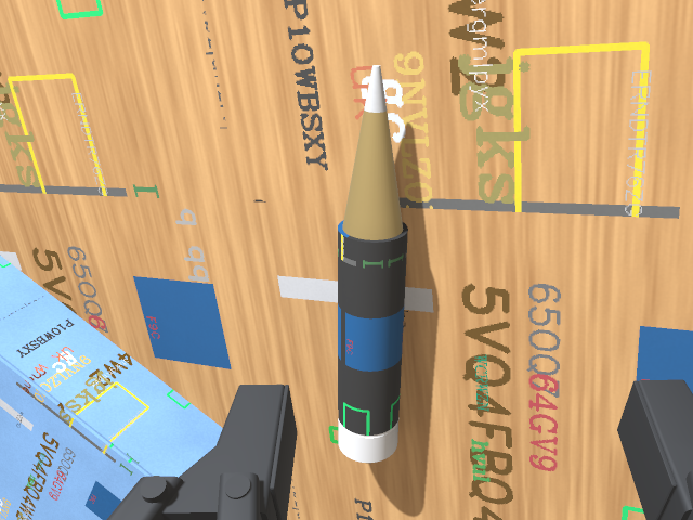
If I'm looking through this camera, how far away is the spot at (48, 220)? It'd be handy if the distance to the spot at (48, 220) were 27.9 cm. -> 23.4 cm
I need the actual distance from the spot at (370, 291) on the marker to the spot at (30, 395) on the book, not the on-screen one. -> 13 cm
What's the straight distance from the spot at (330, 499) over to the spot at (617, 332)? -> 12.1 cm
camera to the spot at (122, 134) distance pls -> 20.4 cm
